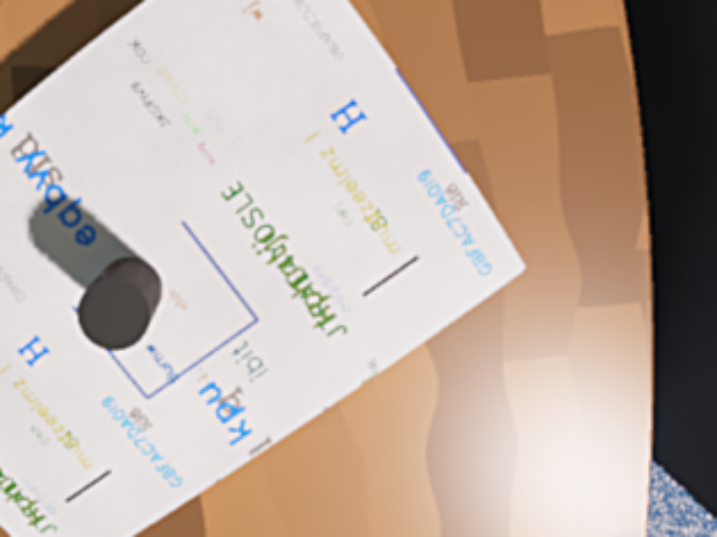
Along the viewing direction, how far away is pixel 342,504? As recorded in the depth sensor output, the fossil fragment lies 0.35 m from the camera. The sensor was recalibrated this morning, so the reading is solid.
0.291 m
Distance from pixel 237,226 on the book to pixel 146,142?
0.04 m
